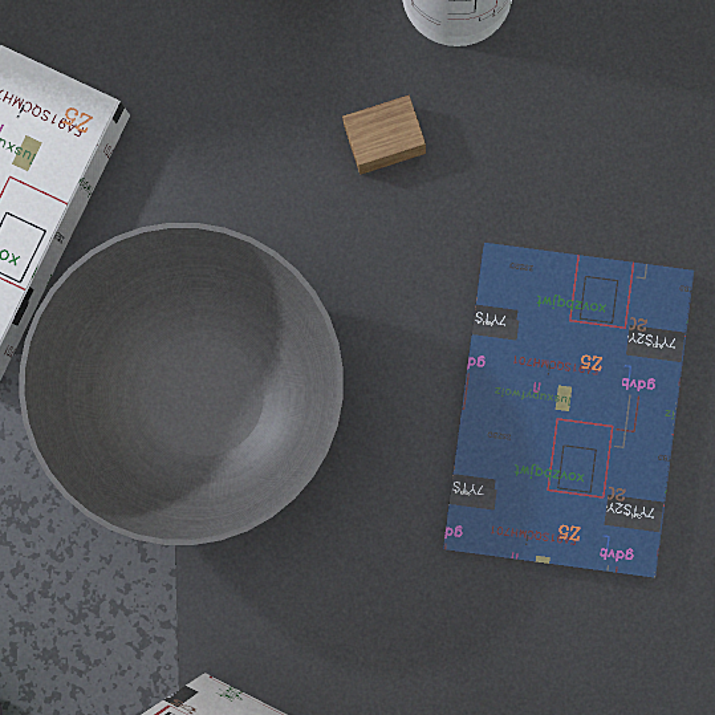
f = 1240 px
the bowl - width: 0.176 m
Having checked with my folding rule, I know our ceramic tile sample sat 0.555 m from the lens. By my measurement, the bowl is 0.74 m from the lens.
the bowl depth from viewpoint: 0.74 m
